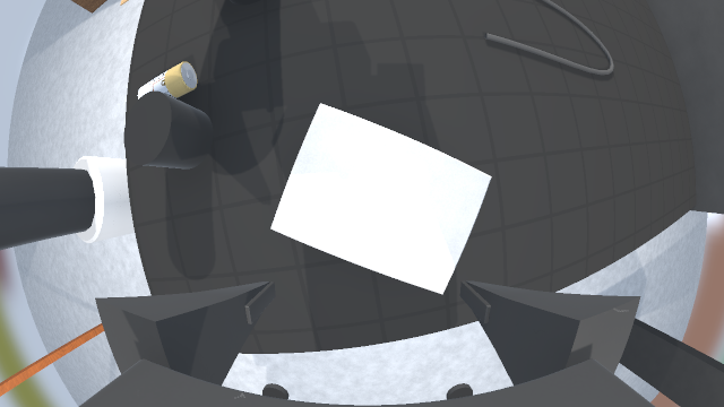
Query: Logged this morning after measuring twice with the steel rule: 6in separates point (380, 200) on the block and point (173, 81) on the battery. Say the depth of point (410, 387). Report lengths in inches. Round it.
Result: 36
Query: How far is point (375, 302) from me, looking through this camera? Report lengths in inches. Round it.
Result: 6
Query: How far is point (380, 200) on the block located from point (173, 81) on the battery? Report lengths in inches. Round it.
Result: 6
